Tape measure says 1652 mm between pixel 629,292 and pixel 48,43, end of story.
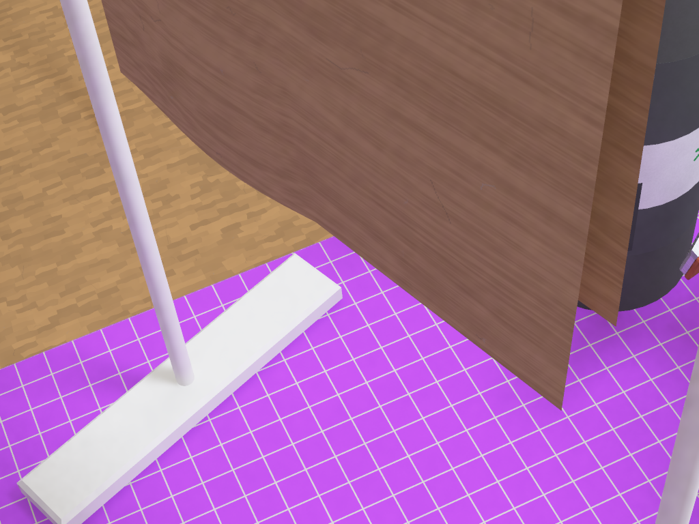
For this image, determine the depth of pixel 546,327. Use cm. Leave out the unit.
29.8

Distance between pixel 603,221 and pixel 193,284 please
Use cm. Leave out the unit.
150.2

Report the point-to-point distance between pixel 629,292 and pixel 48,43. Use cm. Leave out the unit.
165.2

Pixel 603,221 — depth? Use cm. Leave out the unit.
28.9

